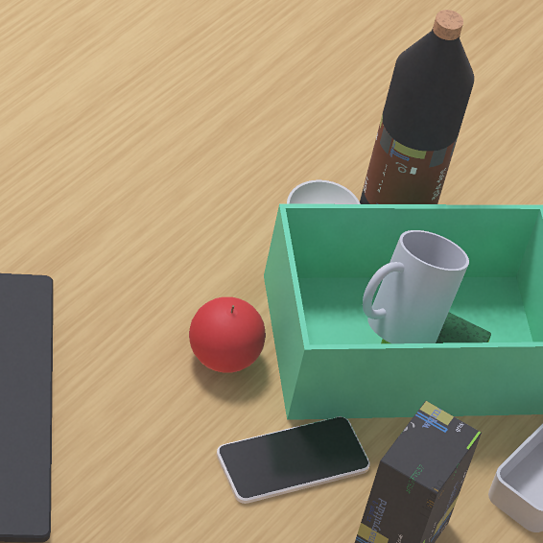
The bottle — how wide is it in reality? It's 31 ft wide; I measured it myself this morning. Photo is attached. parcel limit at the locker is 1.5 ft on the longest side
About 0.3 ft, going by the photo. Is 31 ft a typo?
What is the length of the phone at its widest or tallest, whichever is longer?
Approximately 0.5 ft
